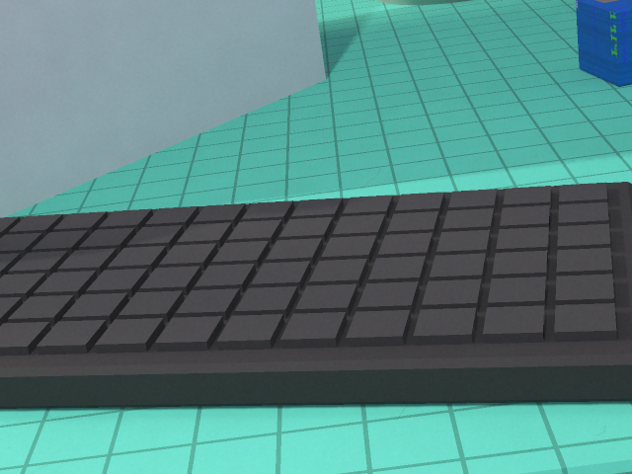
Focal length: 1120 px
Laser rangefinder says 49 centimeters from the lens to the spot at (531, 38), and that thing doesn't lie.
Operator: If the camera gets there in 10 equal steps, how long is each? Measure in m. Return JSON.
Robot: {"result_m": 0.049}
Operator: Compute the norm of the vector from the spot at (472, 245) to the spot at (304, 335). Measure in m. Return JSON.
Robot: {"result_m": 0.052}
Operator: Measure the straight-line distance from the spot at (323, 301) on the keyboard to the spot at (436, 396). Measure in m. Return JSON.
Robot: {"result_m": 0.037}
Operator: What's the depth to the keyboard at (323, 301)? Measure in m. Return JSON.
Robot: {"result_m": 0.243}
